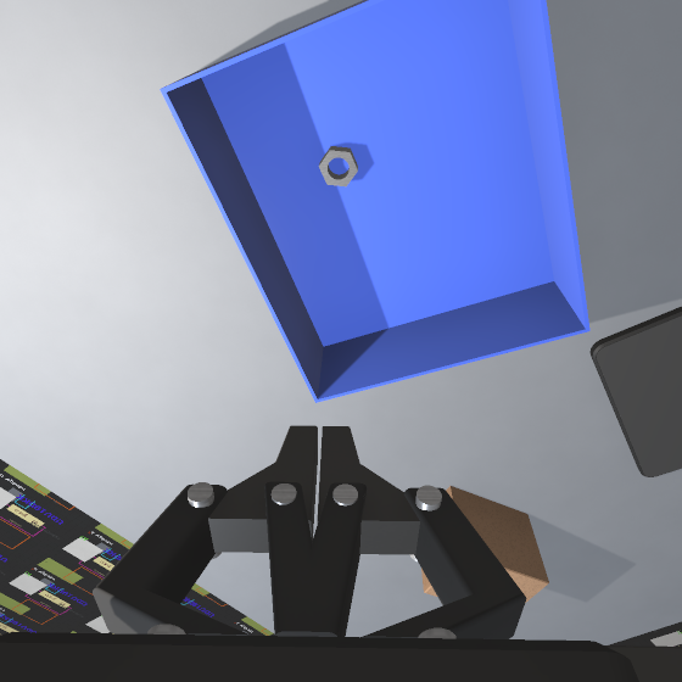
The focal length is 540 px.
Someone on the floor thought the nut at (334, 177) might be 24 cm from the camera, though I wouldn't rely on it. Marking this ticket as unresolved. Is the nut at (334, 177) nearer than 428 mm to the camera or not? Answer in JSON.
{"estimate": true}
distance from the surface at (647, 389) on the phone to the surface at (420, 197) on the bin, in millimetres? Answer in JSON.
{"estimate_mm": 219}
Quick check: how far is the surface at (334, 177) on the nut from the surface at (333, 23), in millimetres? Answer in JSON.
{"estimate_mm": 76}
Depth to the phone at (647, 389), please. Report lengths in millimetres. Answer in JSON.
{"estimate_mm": 383}
